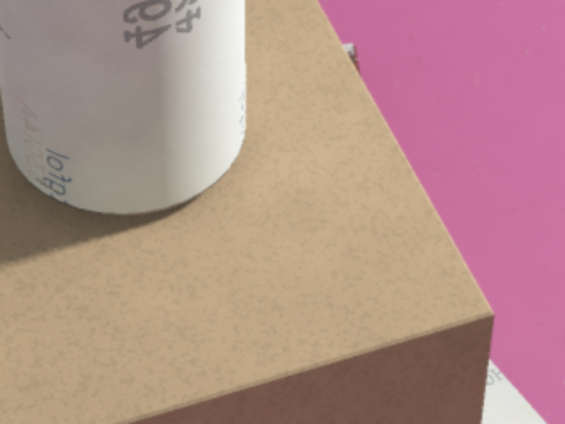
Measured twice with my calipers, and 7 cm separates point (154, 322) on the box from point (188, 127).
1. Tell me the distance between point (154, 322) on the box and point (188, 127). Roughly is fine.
That's given as 7 cm.
